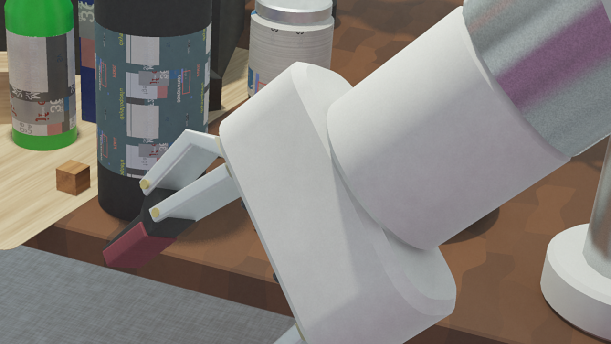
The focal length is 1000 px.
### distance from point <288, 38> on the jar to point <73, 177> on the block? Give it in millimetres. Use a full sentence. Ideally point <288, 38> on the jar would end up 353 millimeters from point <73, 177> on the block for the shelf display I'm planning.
The segment joining point <288, 38> on the jar and point <73, 177> on the block has a length of 267 millimeters.

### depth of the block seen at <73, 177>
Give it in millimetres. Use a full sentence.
Measured from the camera, the block seen at <73, 177> is 816 millimeters away.

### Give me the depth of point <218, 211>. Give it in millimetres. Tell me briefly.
Point <218, 211> is at a depth of 818 millimeters.

